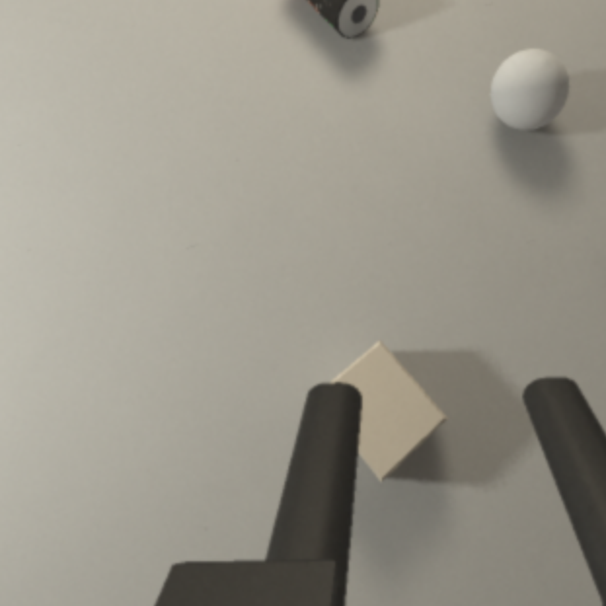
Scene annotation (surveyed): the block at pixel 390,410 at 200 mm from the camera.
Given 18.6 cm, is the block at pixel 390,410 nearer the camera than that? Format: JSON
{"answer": false}
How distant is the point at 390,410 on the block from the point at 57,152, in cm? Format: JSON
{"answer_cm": 24.9}
